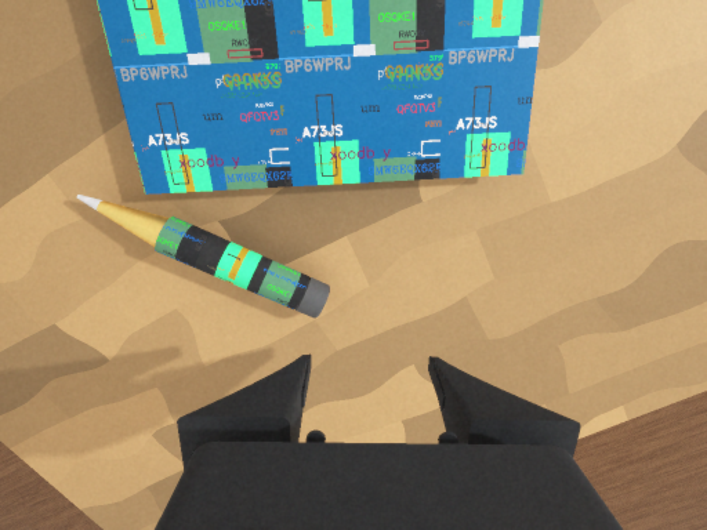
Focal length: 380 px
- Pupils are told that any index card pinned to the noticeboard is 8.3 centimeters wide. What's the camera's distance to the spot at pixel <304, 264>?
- 19.9 centimeters
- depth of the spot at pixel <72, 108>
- 16.9 centimeters
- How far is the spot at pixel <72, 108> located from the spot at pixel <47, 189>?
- 4.2 centimeters
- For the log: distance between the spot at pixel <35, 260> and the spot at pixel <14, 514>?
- 183.3 centimeters
